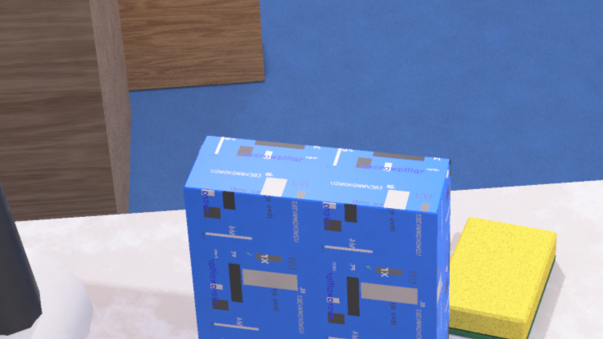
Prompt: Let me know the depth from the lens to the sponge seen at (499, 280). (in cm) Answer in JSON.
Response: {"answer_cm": 131}

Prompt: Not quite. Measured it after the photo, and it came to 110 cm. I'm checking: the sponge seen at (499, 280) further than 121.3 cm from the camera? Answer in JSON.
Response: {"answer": false}

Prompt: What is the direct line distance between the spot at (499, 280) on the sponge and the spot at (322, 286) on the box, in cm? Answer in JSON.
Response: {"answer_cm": 17.4}

